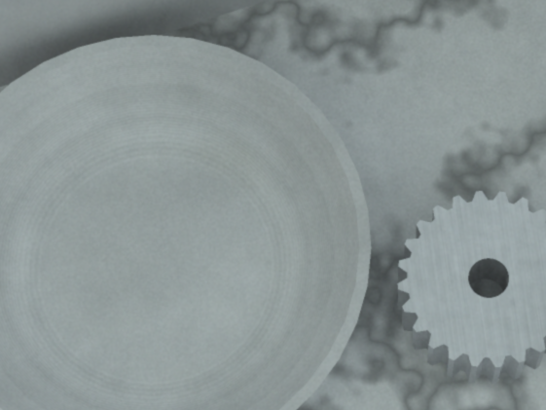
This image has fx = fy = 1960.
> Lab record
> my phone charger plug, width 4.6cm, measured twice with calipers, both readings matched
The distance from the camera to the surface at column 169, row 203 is 52.9cm.
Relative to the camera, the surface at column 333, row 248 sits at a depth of 51.1cm.
